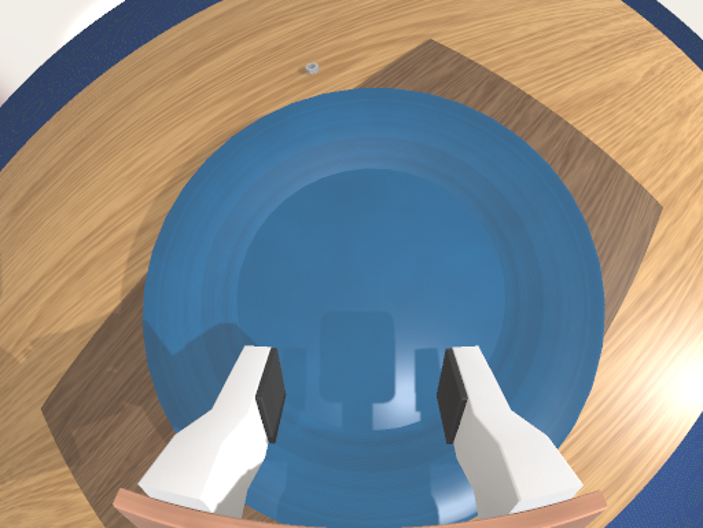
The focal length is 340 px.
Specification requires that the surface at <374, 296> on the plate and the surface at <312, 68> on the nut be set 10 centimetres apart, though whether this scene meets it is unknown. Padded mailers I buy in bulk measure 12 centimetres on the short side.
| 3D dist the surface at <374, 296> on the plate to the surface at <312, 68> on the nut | 20 centimetres. |
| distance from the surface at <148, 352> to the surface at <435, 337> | 16 centimetres. |
